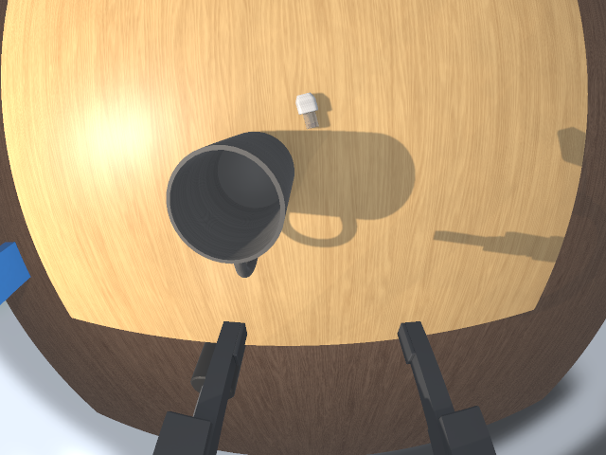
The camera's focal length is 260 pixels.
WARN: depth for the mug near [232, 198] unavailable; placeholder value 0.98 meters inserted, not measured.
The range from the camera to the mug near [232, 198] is 0.265 meters.
